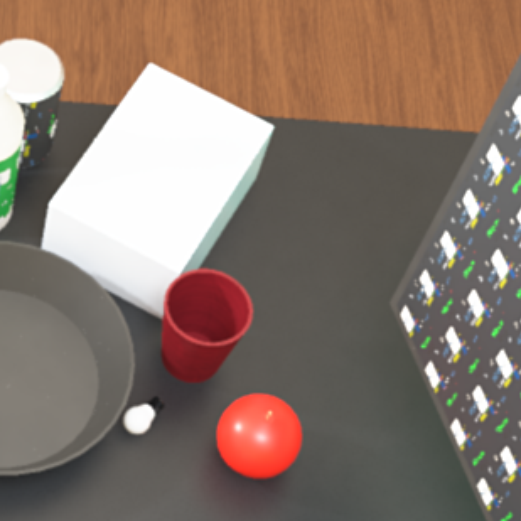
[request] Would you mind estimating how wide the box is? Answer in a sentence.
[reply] The box measures 0.14 meters across.
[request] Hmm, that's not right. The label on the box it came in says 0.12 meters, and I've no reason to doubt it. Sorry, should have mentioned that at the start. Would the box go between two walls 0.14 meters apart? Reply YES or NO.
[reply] YES
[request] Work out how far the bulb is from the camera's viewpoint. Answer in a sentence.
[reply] In camera coordinates, the bulb has a depth of 1.24 meters.
